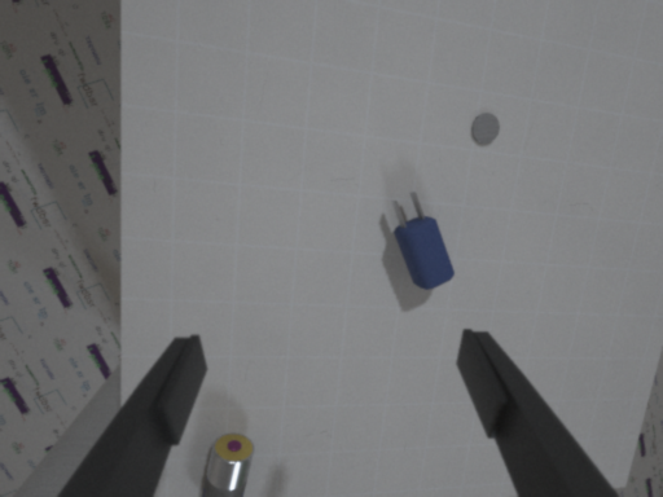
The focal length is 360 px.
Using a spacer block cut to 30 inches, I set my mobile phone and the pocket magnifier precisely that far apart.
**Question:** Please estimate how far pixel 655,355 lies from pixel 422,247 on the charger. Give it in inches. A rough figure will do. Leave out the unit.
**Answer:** 10

